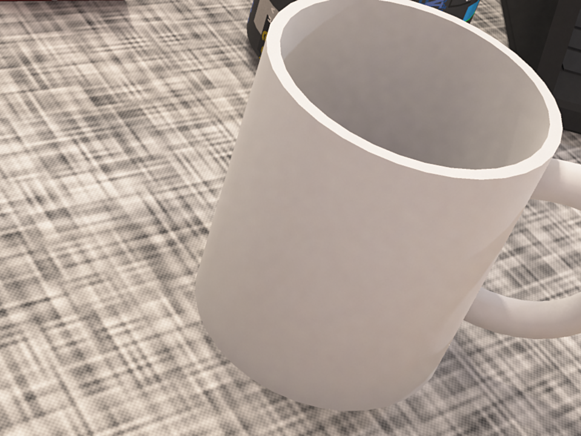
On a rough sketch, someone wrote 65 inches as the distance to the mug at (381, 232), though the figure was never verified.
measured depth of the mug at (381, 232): 8.5 inches
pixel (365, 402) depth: 9.9 inches
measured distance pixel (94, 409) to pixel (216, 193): 3.4 inches
